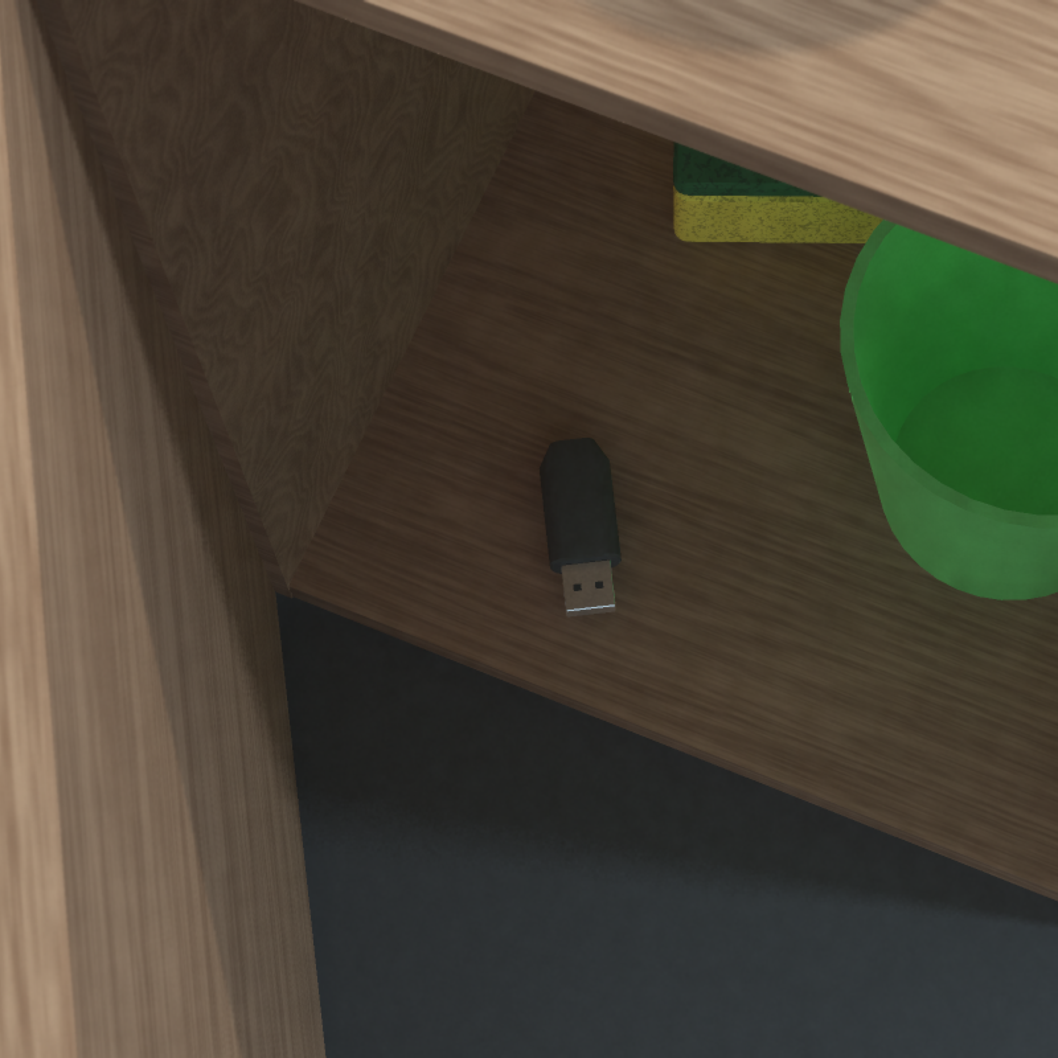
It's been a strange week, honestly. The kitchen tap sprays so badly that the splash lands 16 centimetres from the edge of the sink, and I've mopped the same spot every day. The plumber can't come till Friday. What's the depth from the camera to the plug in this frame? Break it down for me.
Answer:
Physical size ≈ 1.7 cm
Edges: (547, 530), (616, 522)
Size in the image = √((616 − 547)² + (530 − 522)²) = 69 px
Focal length ≈ 2850 px
Distance from the camera = focal length × physical size / size in the image = 2850 × 1.7 / 69 = 70.2 cm
